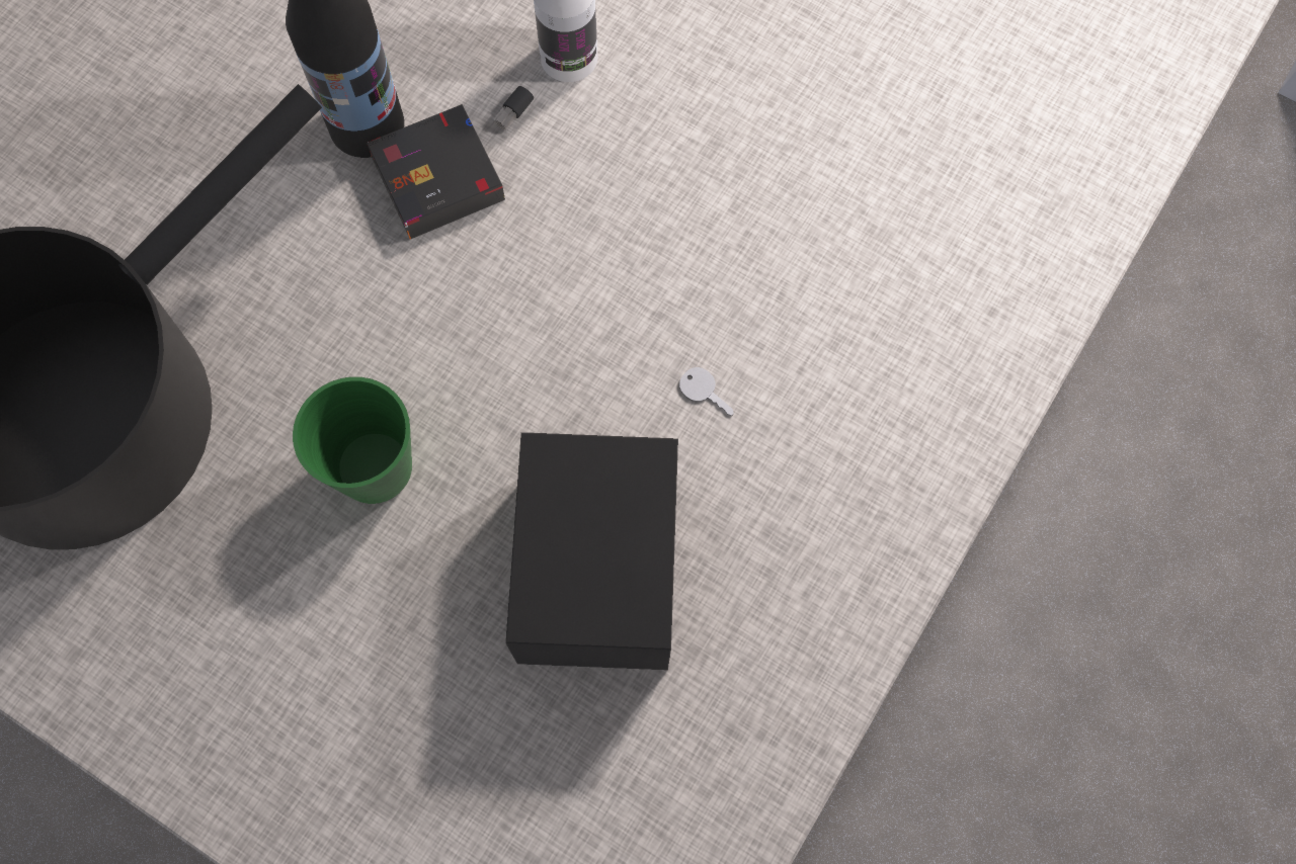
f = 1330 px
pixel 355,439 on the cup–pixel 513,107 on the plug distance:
29.3cm.
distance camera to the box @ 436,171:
101.3cm.
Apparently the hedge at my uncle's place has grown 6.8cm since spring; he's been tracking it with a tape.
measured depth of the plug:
104.6cm.
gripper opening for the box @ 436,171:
8cm.
